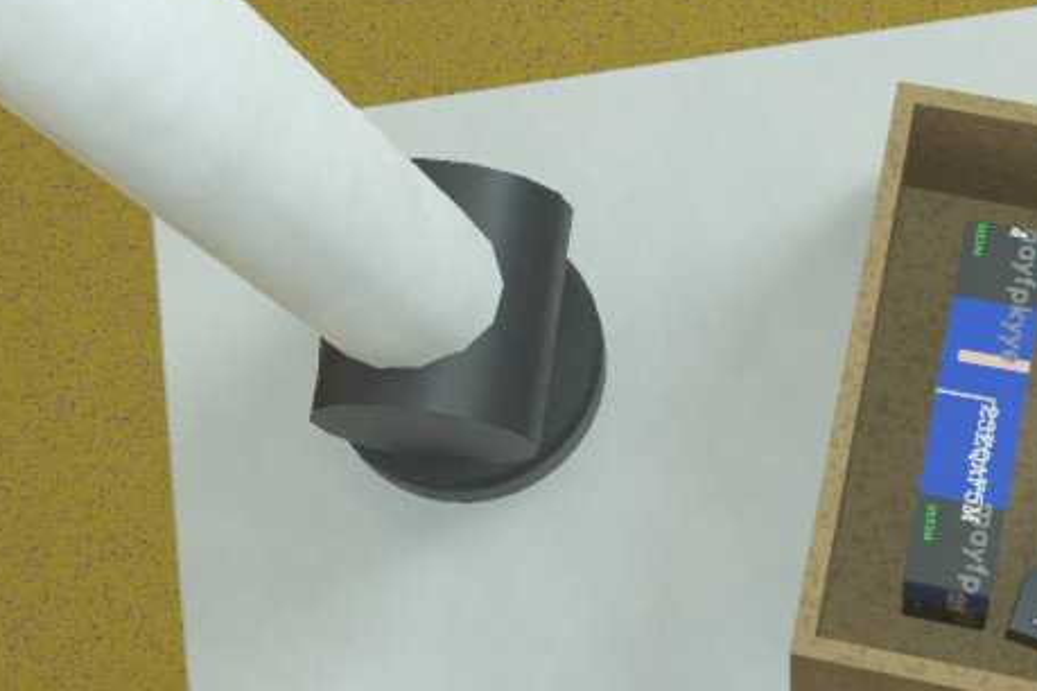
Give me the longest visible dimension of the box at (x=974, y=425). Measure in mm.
~181mm

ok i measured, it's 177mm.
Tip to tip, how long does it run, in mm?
177mm

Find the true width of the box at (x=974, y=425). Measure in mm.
~36mm

